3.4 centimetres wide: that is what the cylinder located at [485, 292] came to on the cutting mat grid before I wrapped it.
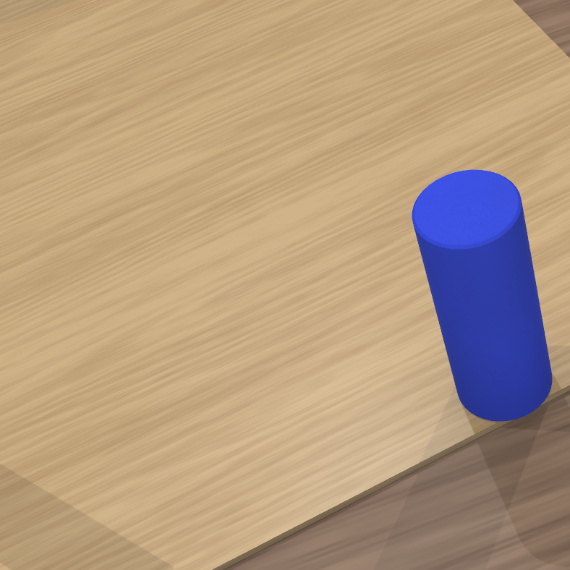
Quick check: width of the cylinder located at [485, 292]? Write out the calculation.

Physical size ≈ 3.4 cm (from the question)
No estimate is needed, so the answer is 3.4 cm.
